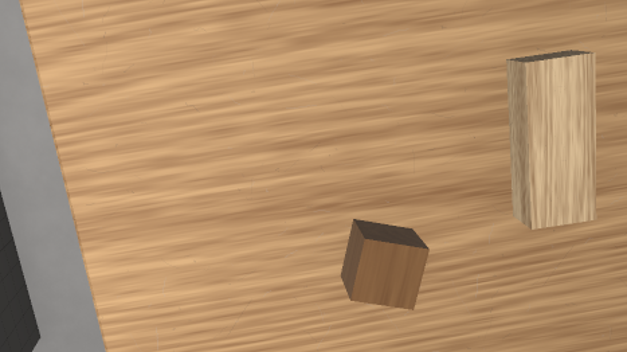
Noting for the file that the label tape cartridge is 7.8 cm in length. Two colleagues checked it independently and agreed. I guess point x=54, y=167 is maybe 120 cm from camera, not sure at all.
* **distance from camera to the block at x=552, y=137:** 37 cm
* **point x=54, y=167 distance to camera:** 112.9 cm
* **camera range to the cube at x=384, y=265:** 36.5 cm
